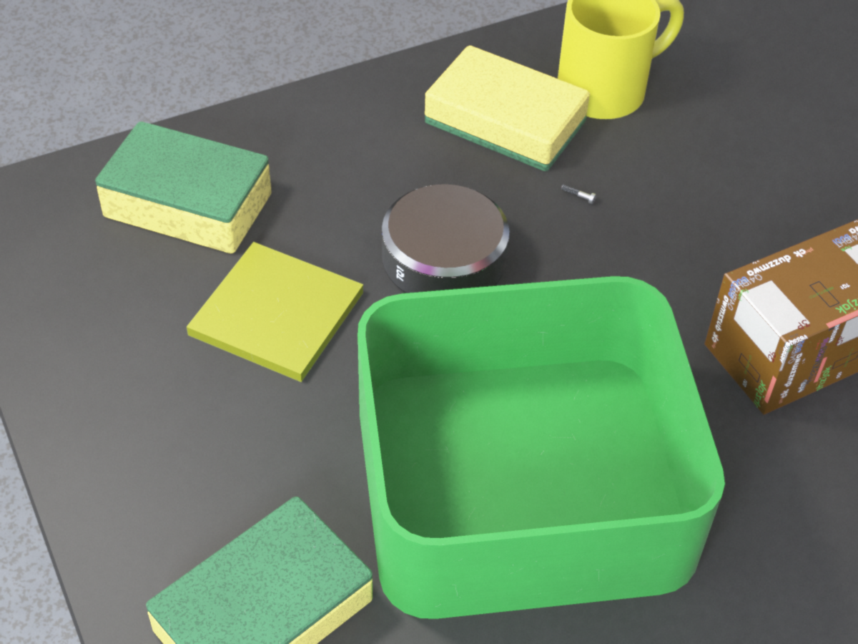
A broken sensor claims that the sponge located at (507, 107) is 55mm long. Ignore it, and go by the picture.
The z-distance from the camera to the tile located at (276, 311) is 888mm.
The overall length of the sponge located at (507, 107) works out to 109mm.
